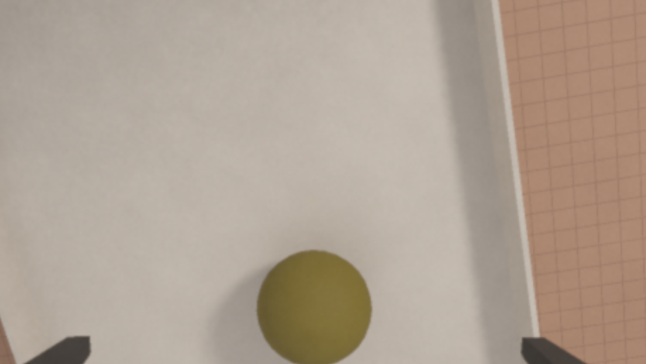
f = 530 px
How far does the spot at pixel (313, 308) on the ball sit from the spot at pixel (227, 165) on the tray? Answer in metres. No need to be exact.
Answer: Measured in 3D, the distance from the spot at pixel (227, 165) on the tray to the spot at pixel (313, 308) on the ball is 0.07 metres.
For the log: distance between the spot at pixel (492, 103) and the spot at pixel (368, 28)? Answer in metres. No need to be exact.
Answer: The spot at pixel (492, 103) and the spot at pixel (368, 28) are 0.05 metres apart.
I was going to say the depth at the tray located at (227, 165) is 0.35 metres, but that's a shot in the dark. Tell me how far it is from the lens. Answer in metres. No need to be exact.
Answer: The tray located at (227, 165) sits 0.21 metres from the camera.
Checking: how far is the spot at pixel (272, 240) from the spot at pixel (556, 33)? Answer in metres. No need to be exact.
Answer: Measured in 3D, the distance from the spot at pixel (272, 240) to the spot at pixel (556, 33) is 0.13 metres.
